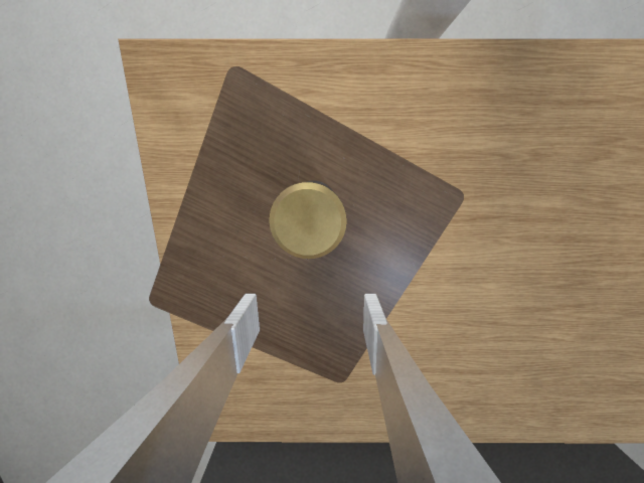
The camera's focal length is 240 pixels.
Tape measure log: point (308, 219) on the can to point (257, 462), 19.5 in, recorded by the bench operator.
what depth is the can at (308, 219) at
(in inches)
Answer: 5.5 in
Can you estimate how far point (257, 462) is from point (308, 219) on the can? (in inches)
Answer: 19.5 in
